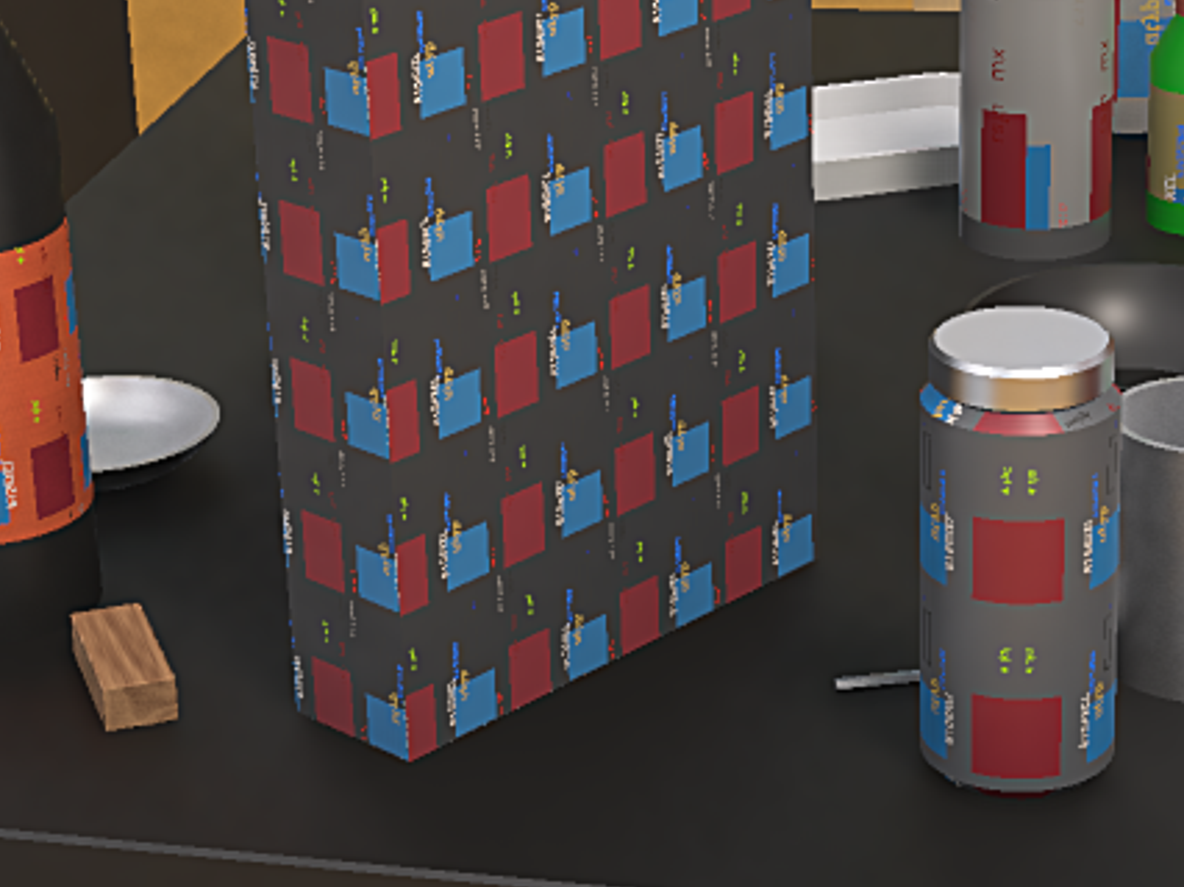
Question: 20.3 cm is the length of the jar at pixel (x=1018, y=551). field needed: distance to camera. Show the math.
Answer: Actual span ≈ 20.3 cm (given)
Opposite edges: (1021, 307), (1021, 796)
Span in the image = 796 - 307 = 489 px
Focal length ≈ 3550 px
Distance from the camera = focal length × actual span / span in the image = 3550 × 20.3 / 489 = 147.4 cm
